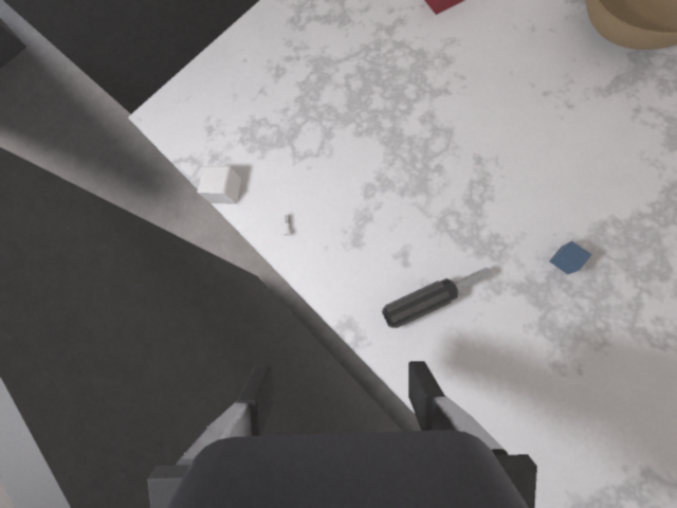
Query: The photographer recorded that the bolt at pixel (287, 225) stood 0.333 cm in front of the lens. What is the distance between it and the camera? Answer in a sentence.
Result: 0.333 cm can't be right. It looks like about 0.333 m.
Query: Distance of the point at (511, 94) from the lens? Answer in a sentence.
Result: That's 0.344 m.
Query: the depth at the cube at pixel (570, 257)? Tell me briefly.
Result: 0.275 m from the camera.
